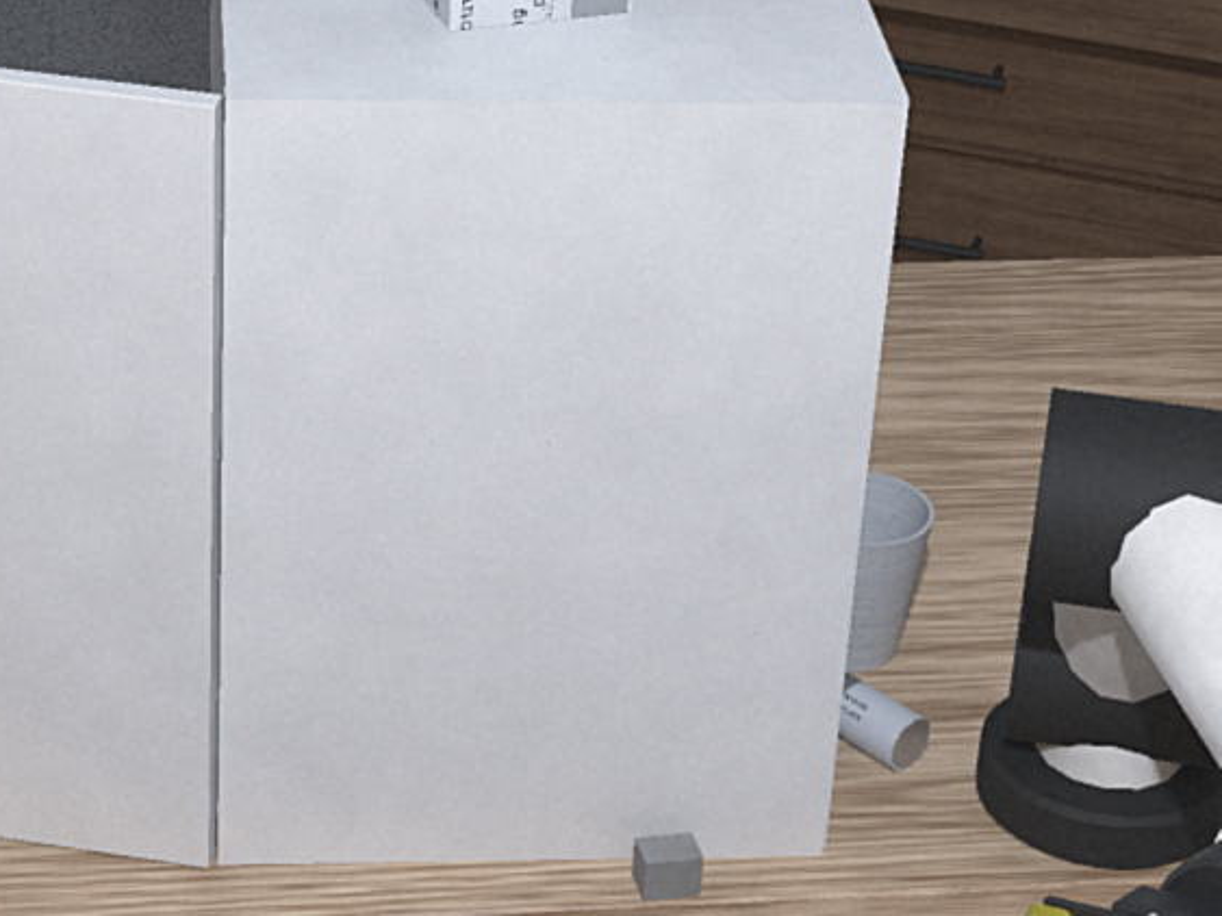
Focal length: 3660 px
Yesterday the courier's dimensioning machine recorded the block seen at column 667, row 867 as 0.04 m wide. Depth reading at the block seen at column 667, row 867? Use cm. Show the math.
Actual span = 4.0 cm (your figure)
Opposite edges: (632, 870), (701, 863)
Span in pixels = √((701 − 632)² + (870 − 863)²) = 69 px
Distance = focal length × actual span / span in pixels = 3660 × 4.0 / 69 = 212.2 cm
